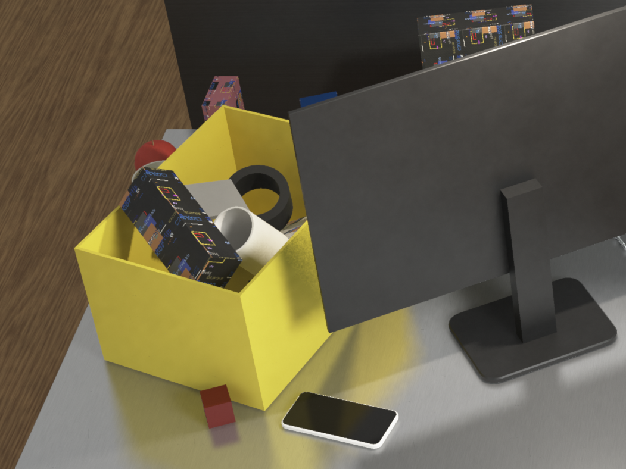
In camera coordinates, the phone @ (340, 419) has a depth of 10.1 feet.
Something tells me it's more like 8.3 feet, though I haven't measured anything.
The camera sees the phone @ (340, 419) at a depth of 10.1 feet.
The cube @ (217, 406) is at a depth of 10.1 feet.
